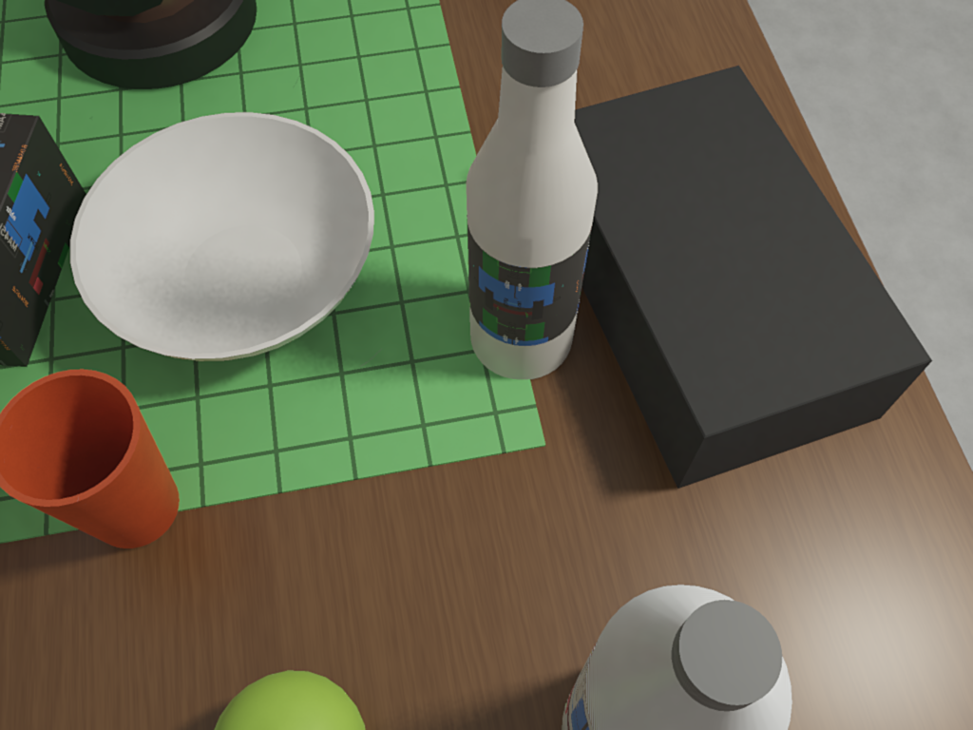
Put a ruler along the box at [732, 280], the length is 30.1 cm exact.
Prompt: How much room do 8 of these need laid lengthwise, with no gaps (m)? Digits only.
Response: 2.408

